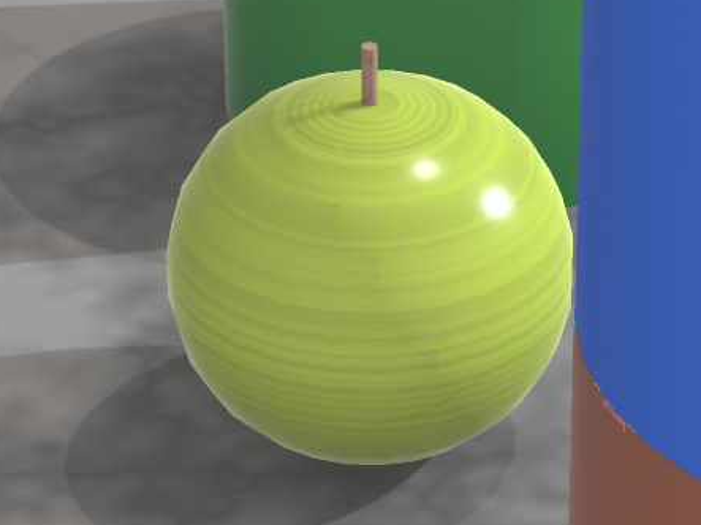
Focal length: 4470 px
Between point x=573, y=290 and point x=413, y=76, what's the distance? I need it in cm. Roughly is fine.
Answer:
7
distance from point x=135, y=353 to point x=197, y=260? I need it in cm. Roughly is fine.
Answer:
6
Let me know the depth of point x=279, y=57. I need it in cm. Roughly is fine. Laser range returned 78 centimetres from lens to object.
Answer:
78
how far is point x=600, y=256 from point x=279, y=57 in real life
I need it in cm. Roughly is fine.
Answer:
34
